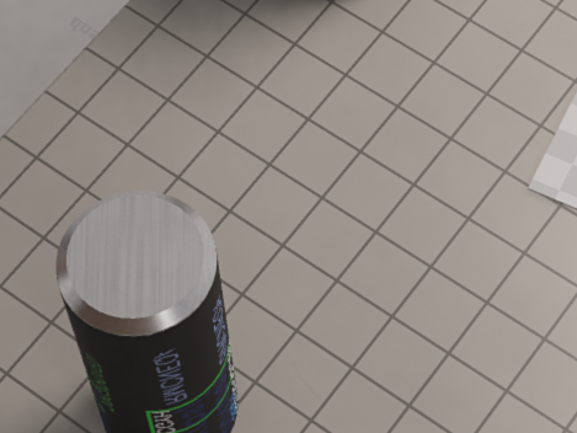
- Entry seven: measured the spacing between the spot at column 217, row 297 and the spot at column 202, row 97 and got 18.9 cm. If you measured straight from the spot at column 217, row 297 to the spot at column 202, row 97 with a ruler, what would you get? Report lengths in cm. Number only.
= 18.9
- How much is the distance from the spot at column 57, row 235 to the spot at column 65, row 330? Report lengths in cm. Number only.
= 4.3
